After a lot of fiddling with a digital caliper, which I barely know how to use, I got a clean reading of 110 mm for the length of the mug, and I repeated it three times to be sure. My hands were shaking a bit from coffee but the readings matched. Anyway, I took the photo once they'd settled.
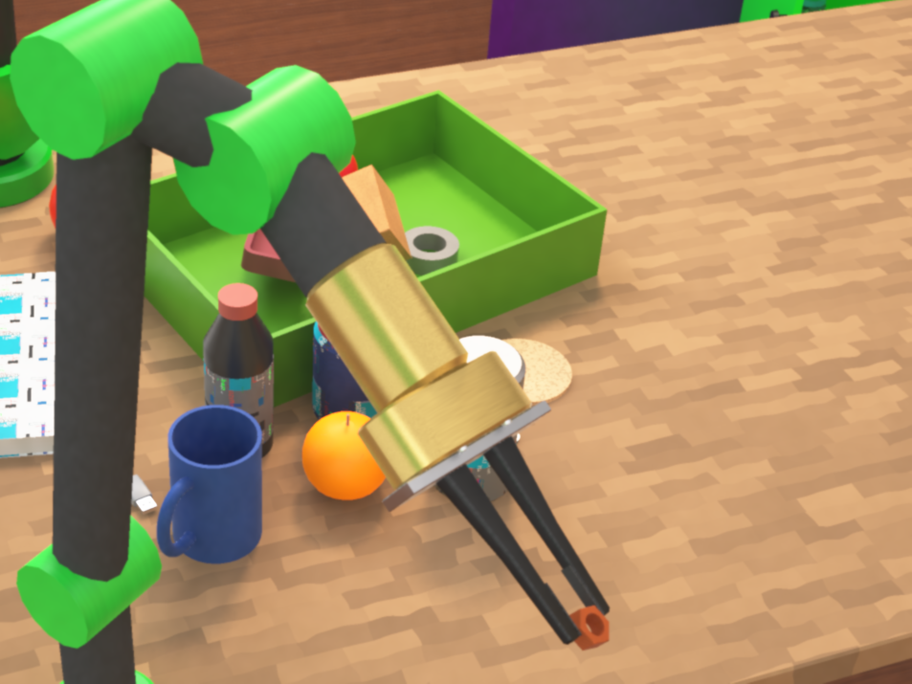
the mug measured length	110 mm
